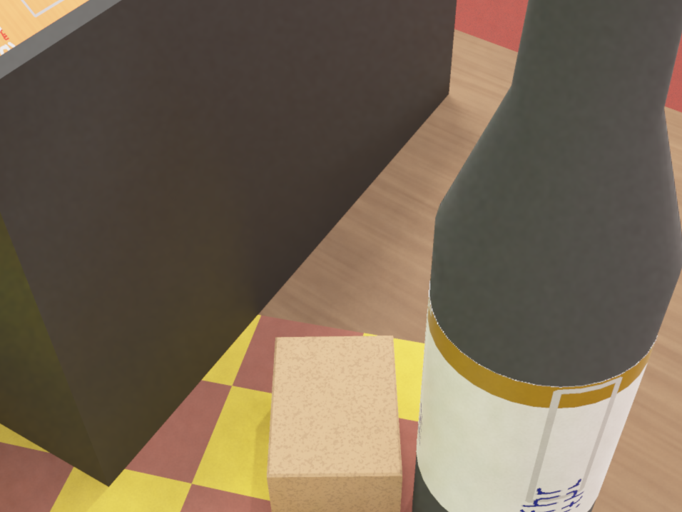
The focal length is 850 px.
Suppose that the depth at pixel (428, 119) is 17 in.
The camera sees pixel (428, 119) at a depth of 17 in.
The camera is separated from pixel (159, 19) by 8.8 in.
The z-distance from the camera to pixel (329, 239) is 14.5 in.
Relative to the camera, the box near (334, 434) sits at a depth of 10.1 in.
